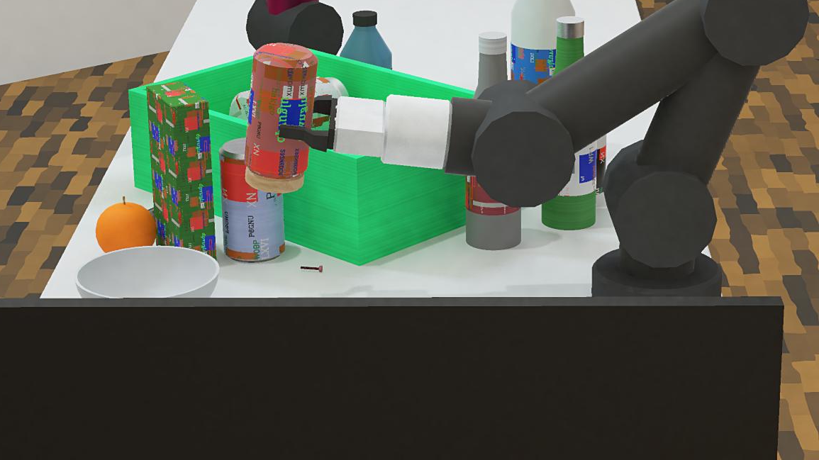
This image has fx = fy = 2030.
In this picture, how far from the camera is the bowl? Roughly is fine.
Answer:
208 cm
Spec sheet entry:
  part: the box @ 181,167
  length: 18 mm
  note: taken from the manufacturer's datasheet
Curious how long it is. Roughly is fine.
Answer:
About 18 cm, going by the photo. Is 18 mm a typo?
